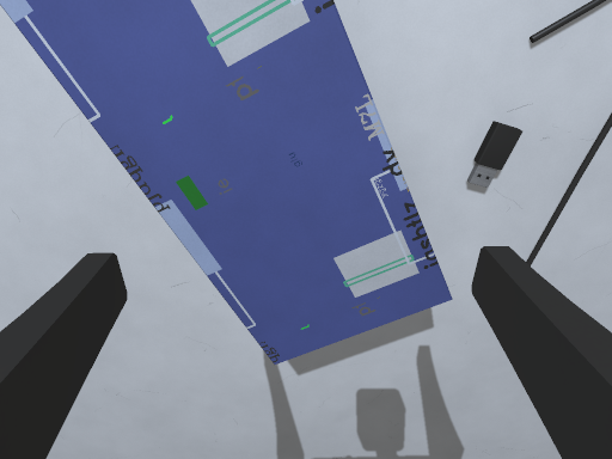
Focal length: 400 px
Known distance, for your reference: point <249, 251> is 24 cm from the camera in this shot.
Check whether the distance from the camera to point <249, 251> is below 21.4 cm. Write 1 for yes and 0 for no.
0
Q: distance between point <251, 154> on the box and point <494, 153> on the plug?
17.5 cm
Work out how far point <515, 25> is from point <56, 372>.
29.3 cm
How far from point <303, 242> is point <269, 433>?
30.4 cm
